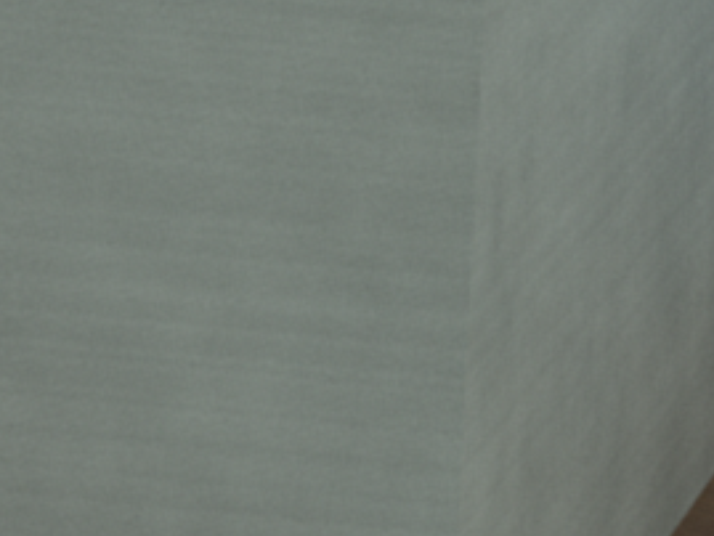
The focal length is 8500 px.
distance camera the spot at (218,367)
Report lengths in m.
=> 1.48
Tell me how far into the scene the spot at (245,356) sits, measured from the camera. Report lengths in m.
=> 1.48
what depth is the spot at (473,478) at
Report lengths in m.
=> 1.49
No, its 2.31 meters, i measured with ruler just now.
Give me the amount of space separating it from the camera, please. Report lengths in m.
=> 2.31
